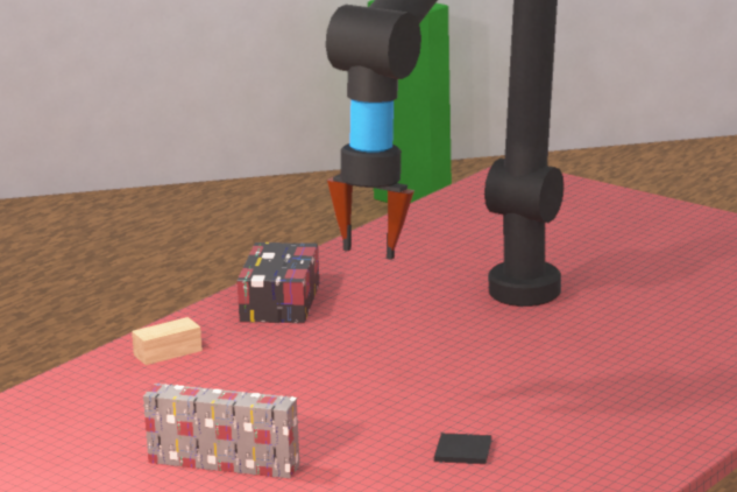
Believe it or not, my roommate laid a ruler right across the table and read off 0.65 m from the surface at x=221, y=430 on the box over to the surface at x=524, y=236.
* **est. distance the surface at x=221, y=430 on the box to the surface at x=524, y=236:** 0.65 m
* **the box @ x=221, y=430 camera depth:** 2.51 m
